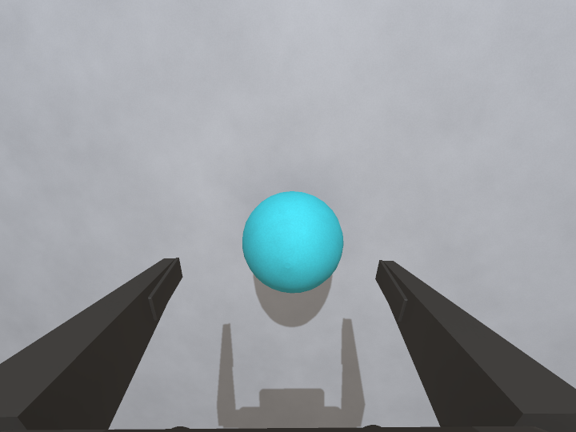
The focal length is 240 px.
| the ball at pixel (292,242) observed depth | 5.2 inches |
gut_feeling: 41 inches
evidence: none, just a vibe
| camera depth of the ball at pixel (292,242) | 5.2 inches |
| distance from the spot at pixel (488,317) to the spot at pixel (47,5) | 16.1 inches |
